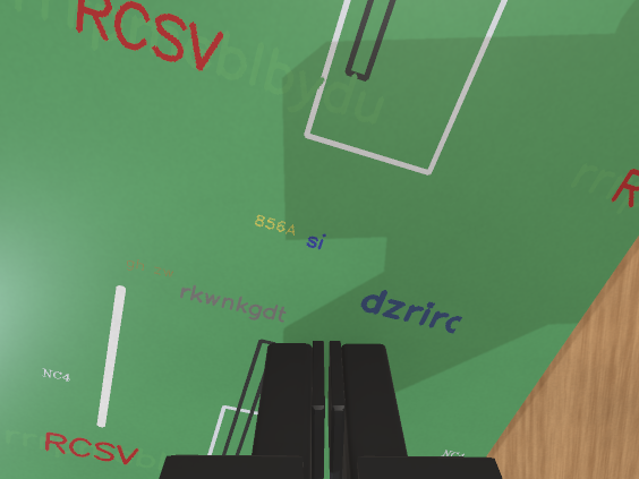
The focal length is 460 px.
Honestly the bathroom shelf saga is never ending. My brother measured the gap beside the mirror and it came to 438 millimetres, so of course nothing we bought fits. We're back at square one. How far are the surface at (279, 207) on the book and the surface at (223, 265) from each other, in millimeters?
roughly 15 millimetres
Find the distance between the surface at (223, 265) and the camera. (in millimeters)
Approximately 81 millimetres.
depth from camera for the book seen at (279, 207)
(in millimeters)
Close to 77 millimetres.
